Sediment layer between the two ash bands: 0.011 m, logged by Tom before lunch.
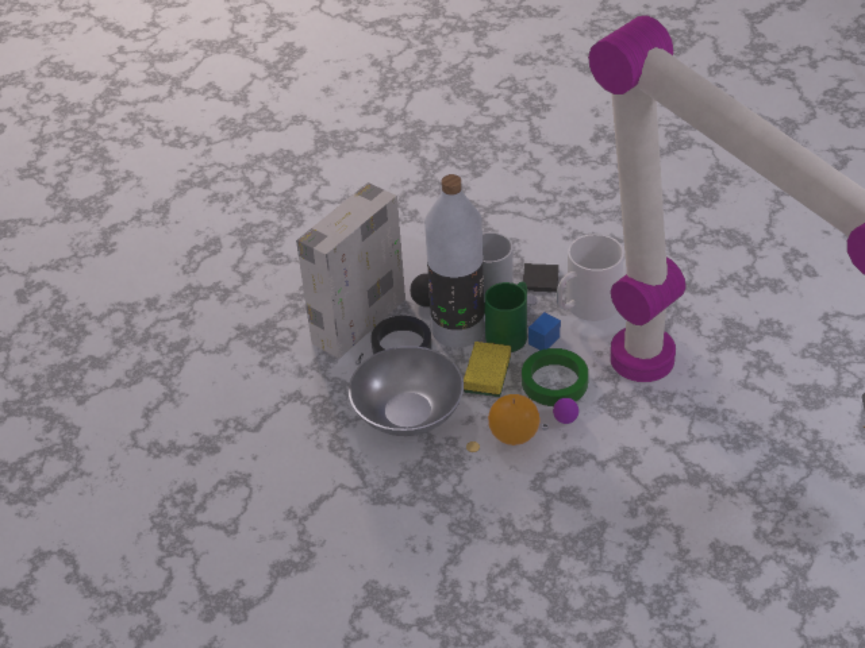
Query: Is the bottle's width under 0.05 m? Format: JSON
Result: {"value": false}
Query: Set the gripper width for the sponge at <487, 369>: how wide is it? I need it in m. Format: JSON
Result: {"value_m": 0.06}
